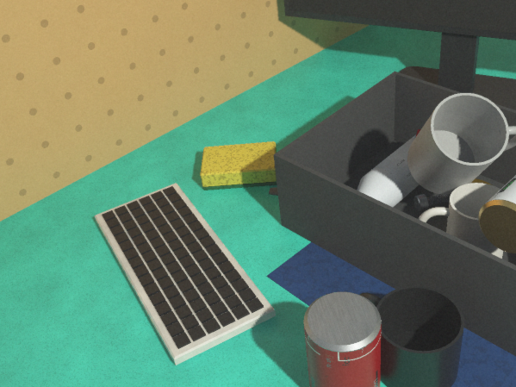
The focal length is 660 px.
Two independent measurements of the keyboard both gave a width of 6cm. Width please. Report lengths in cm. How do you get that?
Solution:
Real size = 6.0 cm (as stated)
Answer: 6.0 cm
